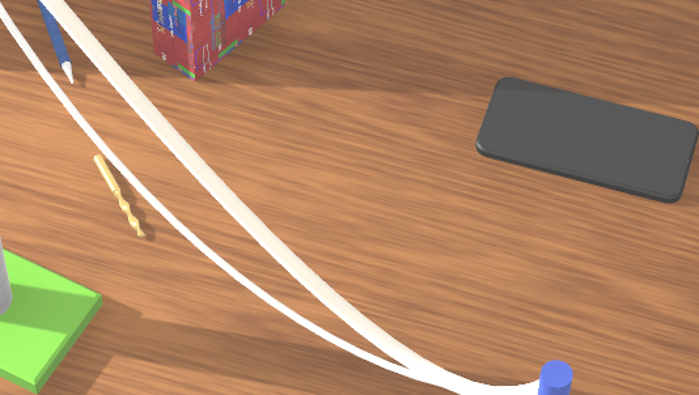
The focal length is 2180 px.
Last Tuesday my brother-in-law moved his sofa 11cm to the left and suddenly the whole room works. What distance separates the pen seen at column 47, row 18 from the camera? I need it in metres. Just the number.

1.52

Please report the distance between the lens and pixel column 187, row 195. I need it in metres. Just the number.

1.44

